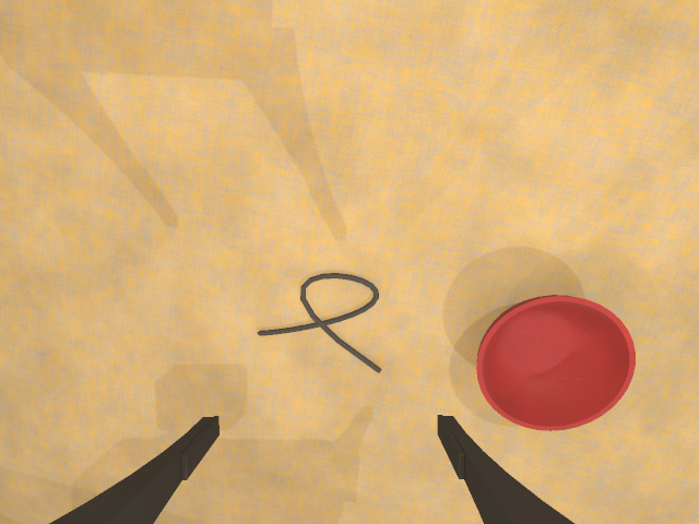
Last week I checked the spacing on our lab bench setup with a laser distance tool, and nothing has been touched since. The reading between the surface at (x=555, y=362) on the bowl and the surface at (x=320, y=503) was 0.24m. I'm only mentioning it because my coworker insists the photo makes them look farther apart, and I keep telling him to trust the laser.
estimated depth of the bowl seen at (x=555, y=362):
0.272m
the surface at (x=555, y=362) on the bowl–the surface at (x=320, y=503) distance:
0.24m
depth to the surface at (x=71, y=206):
0.286m
